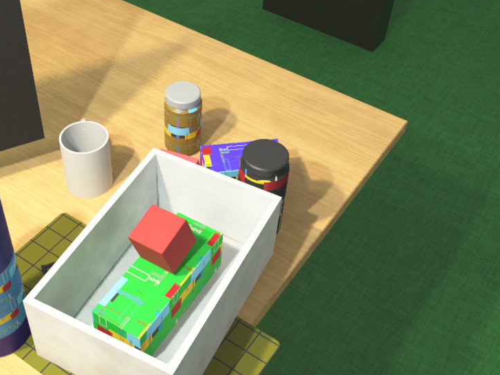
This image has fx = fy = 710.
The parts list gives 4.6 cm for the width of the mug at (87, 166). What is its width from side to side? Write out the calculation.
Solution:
Physical size = 4.6 cm (from the question)
There's nothing to calculate: the width is 4.6 cm.
